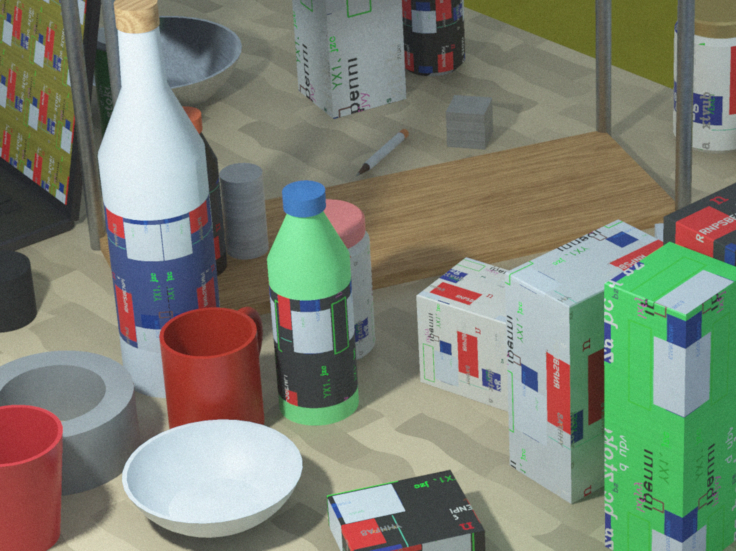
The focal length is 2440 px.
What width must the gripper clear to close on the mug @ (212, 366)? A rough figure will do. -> approximately 7 cm
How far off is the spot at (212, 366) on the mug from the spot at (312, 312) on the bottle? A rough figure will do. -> approximately 8 cm
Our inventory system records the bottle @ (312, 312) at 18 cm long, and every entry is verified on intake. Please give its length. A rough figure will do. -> 18 cm
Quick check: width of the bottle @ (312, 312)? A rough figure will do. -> approximately 6 cm
